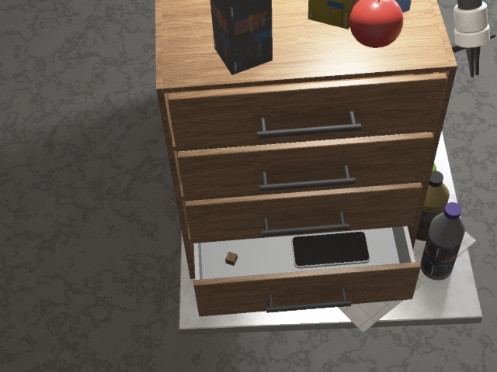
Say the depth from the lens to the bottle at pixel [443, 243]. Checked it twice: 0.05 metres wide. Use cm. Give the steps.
True size ≈ 5.0 cm (given)
Edges: (427, 235), (459, 245)
Apparent size = sqrt((459 - 427)^2 + (245 - 235)^2) = 34 px
Focal length ≈ 820 px
Depth = focal length * true size / apparent size = 820 * 5.0 / 34 = 120.6 cm
